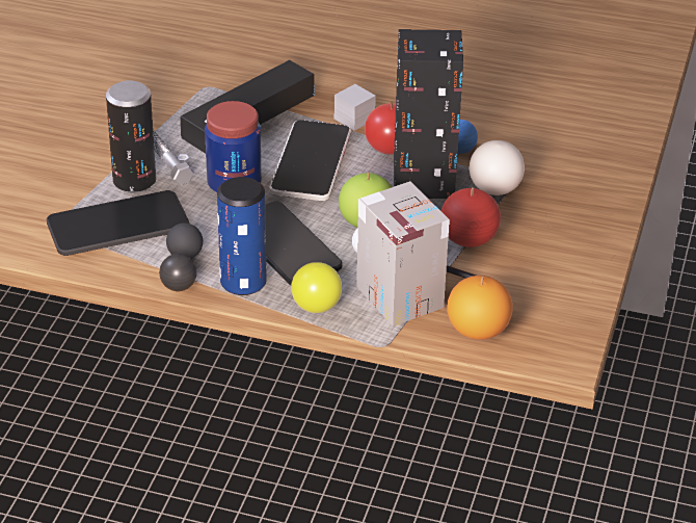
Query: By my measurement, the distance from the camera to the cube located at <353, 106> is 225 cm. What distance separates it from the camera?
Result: 225 cm
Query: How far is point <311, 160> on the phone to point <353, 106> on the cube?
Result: 10 cm
